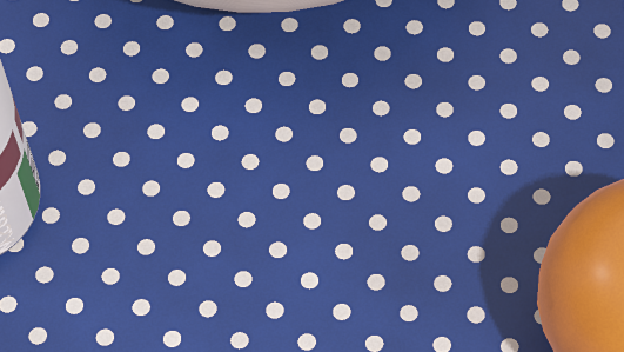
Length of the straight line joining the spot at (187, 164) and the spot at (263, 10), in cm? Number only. 6
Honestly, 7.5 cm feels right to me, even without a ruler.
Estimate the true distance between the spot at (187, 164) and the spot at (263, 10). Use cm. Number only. 6
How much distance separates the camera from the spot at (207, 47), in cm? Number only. 69.6
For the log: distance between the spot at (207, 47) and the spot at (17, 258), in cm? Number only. 10.2
